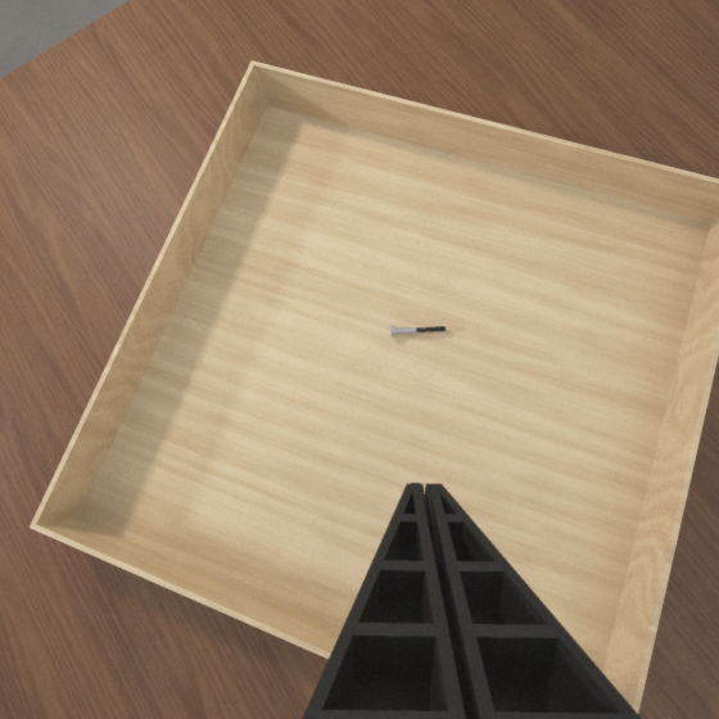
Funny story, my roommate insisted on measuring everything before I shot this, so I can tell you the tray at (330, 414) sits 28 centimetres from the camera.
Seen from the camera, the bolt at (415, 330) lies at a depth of 28.2 centimetres.
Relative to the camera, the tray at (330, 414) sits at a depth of 28 centimetres.
